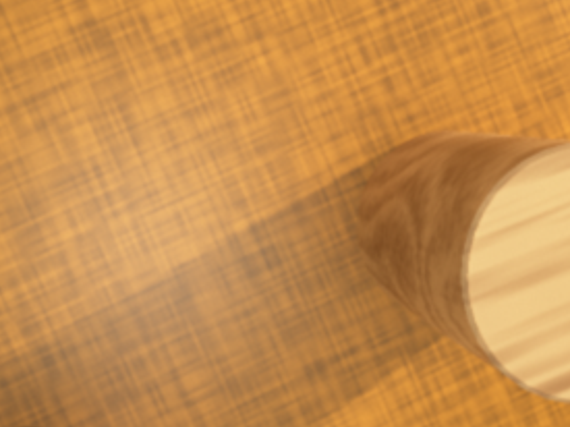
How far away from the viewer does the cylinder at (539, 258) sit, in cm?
18.2
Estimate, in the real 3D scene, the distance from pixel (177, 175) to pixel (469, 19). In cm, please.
7.6
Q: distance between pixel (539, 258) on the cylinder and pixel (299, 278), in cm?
8.2
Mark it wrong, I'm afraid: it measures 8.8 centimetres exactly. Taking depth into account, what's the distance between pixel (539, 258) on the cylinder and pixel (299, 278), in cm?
8.8
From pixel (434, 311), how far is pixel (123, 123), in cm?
8.9
